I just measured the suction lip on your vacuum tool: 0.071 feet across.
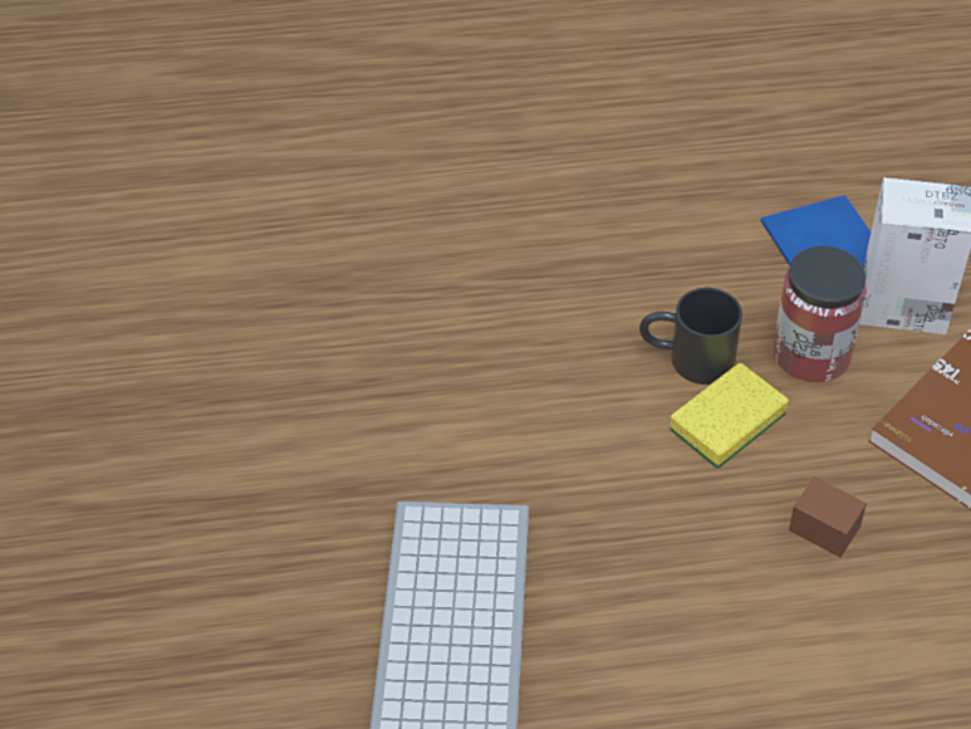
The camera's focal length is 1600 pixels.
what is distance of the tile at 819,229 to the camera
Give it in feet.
about 6 feet
